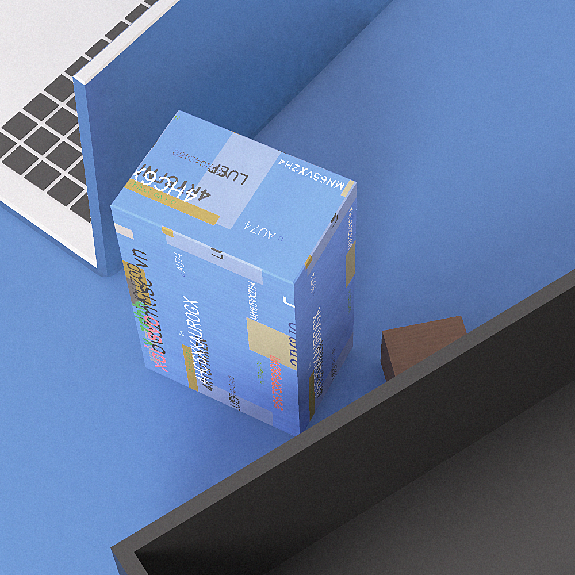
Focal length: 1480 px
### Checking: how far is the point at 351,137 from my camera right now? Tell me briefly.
Roughly 0.921 meters.

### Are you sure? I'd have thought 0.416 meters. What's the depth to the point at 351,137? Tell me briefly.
I'd estimate 0.921 meters.

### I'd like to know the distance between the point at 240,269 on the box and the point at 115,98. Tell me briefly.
Roughly 0.114 meters.

